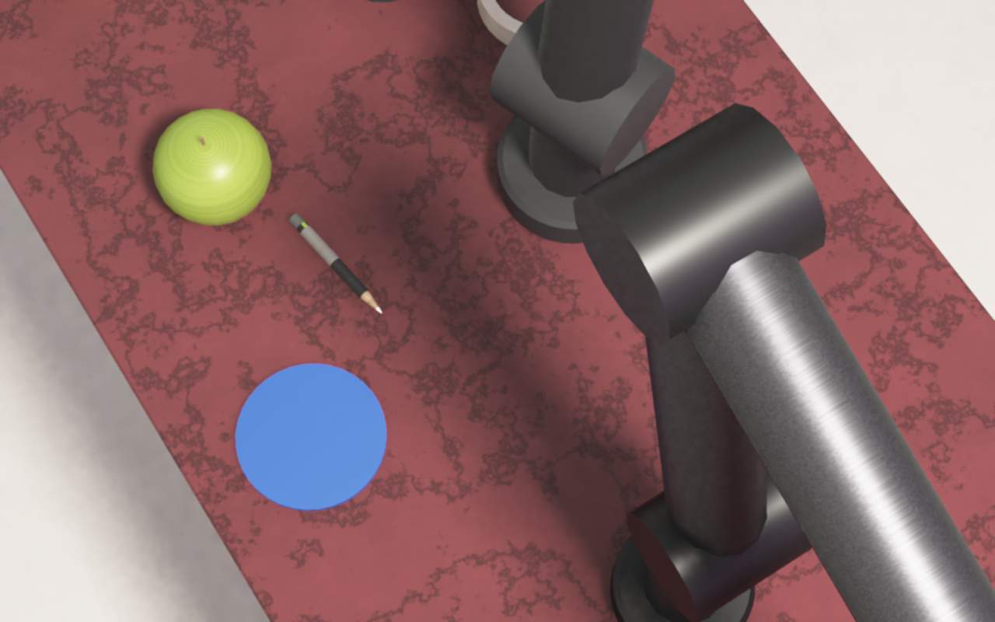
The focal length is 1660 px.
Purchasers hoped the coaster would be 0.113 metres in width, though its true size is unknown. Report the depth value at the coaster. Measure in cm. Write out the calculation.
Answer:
Real size ≈ 10.2 cm
Endpoints: (258, 490), (364, 384)
Size in pixels = √((364 − 258)² + (490 − 384)²) = 150 px
Depth = focal length × real size ÷ size in pixels = 1660 × 10.2 ÷ 150 = 112.9 cm
